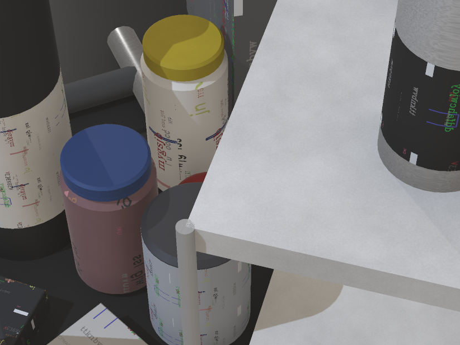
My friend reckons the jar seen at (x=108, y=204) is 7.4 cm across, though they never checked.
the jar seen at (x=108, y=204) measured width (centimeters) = 6
